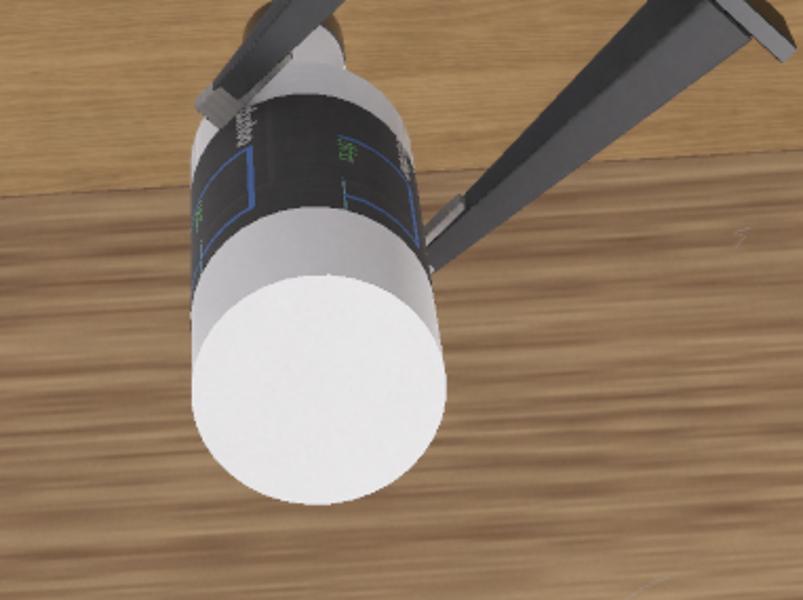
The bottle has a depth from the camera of 32.9 inches.
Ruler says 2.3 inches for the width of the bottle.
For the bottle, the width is 2.3 inches.
